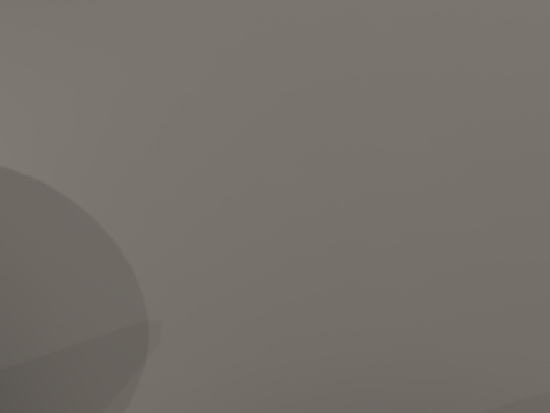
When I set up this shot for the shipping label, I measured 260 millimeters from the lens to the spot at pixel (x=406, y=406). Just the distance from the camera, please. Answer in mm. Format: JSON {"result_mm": 260}
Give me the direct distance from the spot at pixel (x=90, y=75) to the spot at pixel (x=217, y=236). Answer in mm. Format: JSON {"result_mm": 54}
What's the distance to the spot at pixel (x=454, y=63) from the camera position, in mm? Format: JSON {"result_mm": 214}
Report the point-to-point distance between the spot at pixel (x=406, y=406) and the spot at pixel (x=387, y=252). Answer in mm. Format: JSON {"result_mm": 50}
